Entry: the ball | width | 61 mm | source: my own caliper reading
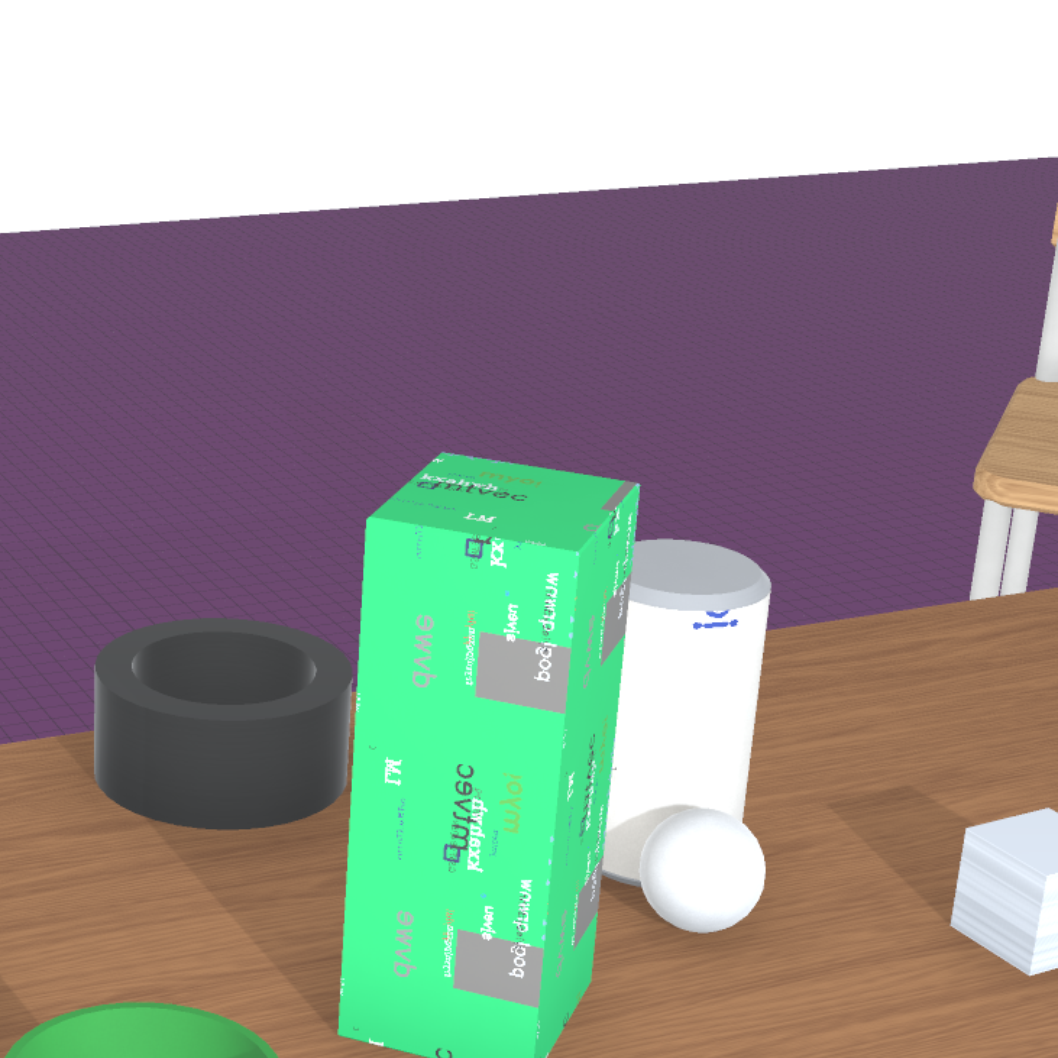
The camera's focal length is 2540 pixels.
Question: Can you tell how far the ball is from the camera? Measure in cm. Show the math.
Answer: Physical size ~ 6.1 cm (from the question)
Edges: (640, 869), (764, 869)
Apparent size = 764 - 640 = 124 px
Distance from the camera = focal length * physical size / apparent size = 2540 * 6.1 / 124 = 125.0 cm
